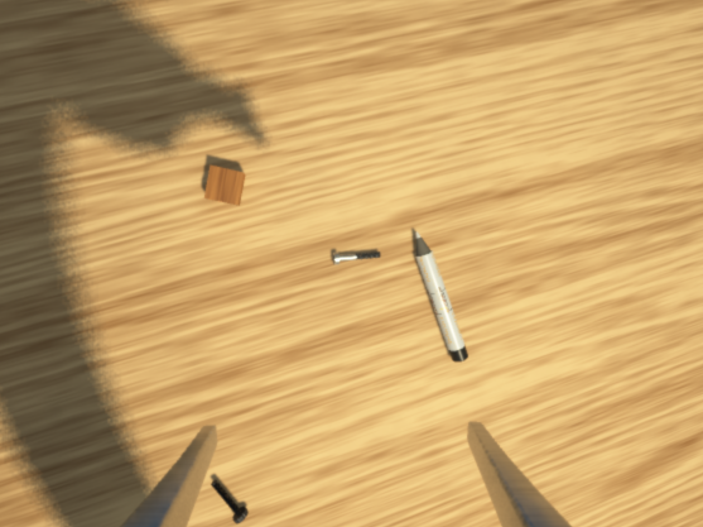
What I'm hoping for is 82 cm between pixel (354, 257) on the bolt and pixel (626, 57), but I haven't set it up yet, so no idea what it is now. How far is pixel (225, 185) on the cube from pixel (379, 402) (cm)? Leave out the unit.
24.9

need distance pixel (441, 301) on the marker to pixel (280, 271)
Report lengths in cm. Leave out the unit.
15.2

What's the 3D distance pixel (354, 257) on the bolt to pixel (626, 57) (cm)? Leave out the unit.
34.4

